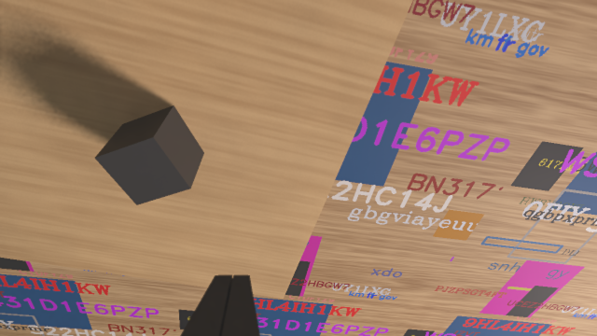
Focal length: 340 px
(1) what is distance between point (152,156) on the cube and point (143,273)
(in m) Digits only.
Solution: 0.137
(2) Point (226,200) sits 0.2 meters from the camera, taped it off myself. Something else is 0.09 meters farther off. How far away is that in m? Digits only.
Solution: 0.29
